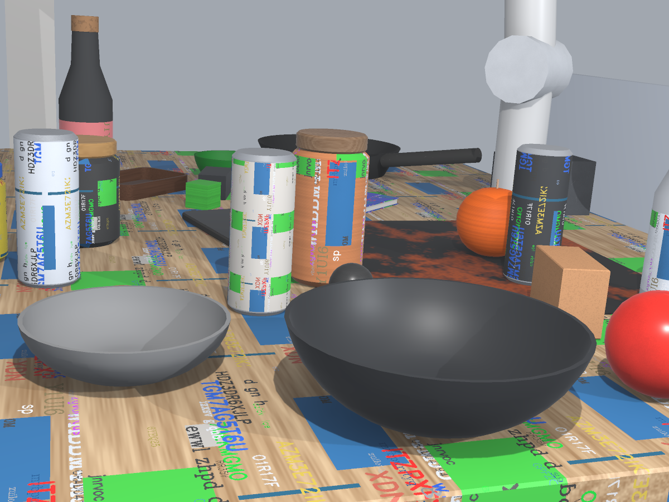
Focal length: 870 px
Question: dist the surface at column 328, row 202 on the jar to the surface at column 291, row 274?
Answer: about 8.1 cm

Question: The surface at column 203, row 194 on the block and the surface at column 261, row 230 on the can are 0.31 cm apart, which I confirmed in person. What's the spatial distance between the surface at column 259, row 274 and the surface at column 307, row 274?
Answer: about 10 cm

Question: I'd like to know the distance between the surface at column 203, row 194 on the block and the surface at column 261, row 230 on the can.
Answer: That 0.31 cm doesn't fit this picture. I'd estimate 42.1 cm.

